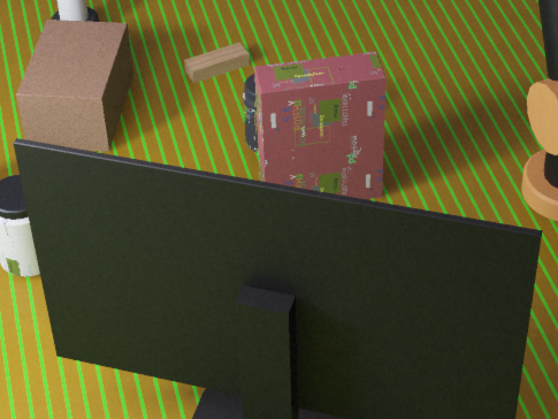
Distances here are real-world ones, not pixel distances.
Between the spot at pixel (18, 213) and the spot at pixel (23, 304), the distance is 0.4 ft.
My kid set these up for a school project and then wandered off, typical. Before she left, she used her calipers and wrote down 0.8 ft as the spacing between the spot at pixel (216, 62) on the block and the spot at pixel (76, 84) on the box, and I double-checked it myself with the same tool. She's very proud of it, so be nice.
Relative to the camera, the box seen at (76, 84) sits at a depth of 6.3 ft.
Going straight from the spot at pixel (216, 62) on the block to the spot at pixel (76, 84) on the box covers 0.8 ft.
